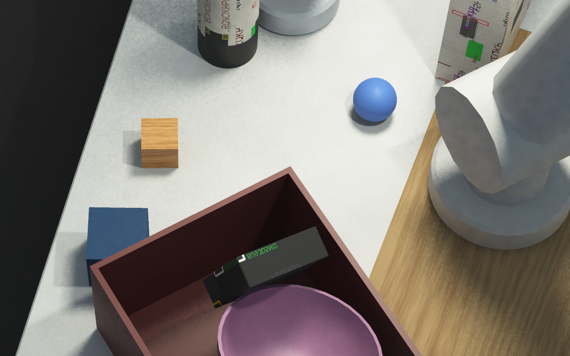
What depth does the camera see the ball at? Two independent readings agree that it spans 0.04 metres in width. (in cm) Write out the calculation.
True size: about 4.0 cm, as given
Endpoints: (356, 87), (393, 111)
Size in the image = sqrt((393 - 356)^2 + (111 - 87)^2) = 44 px
Focal length: about 1800 px
Distance = focal length * true size / size in the image = 1800 * 4.0 / 44 = 163.6 cm
